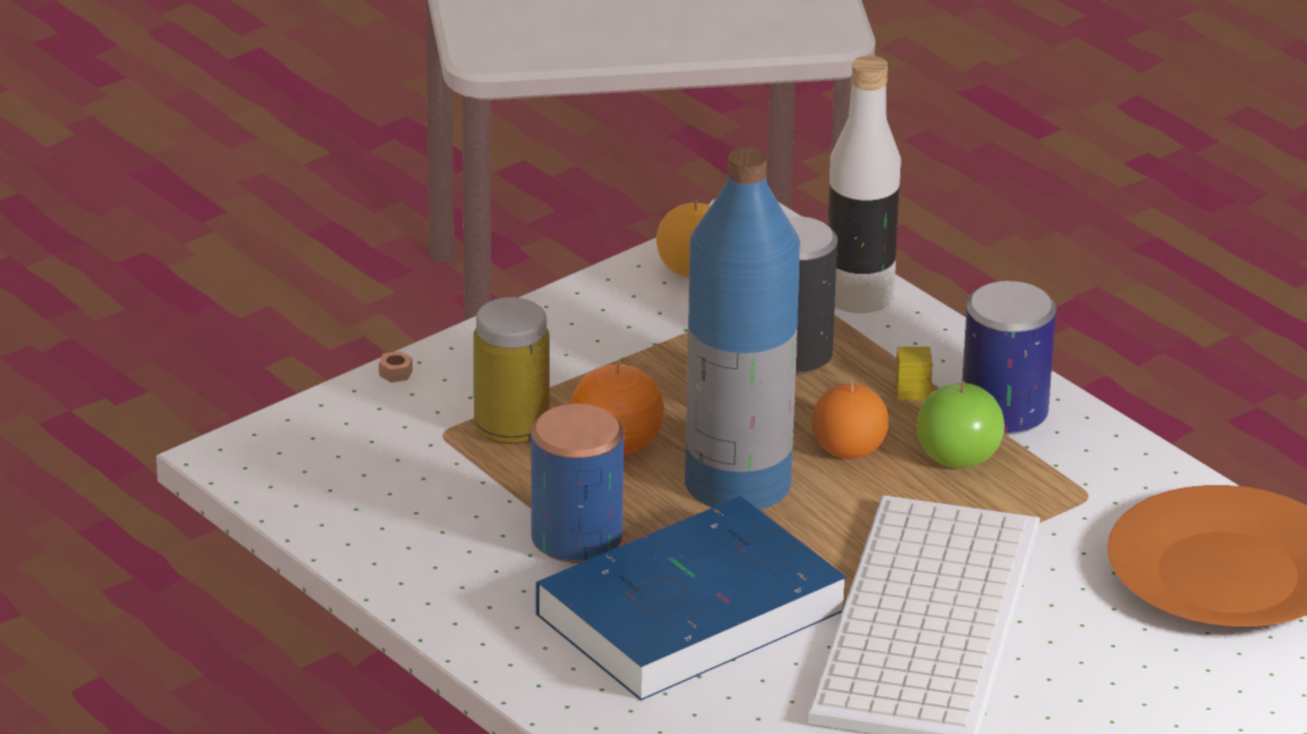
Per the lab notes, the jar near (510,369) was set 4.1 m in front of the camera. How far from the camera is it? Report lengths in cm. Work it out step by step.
Distance from the camera ≈ 410.0 cm (your figure)
There's nothing to calculate: the depth is 410.0 cm.
